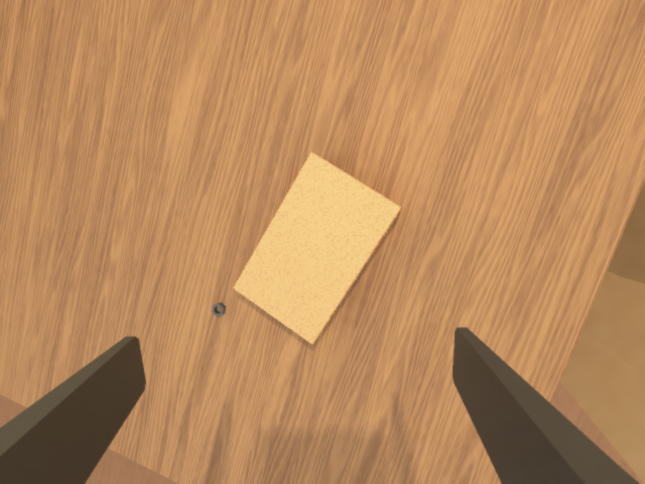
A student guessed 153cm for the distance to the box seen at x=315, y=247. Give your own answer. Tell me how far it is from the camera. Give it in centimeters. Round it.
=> 26cm.
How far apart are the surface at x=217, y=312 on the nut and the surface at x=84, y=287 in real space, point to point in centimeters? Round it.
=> 13cm.
